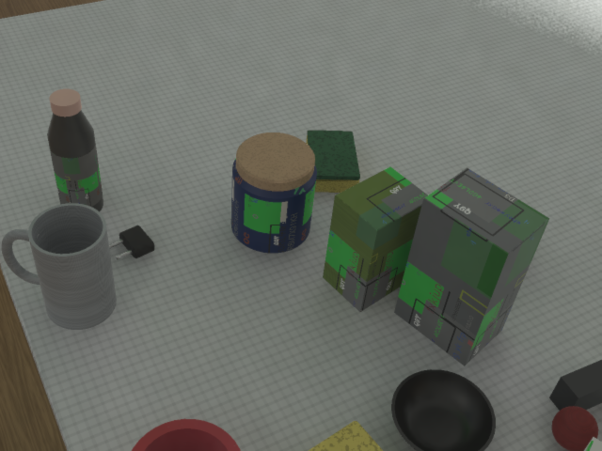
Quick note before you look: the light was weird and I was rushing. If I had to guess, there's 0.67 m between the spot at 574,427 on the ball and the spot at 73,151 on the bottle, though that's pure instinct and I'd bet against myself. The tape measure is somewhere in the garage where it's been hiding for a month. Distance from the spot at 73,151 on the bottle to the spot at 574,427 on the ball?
approx 0.552 m
